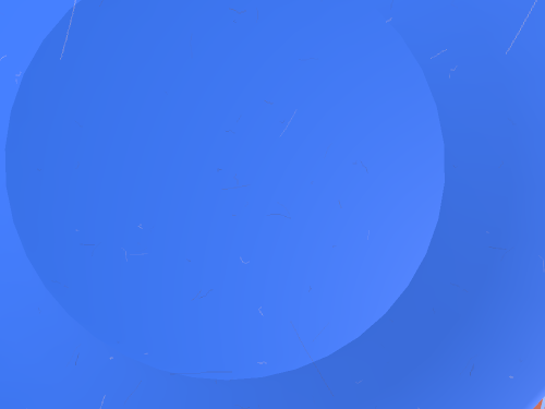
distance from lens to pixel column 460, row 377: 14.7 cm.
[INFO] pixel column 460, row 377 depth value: 14.7 cm
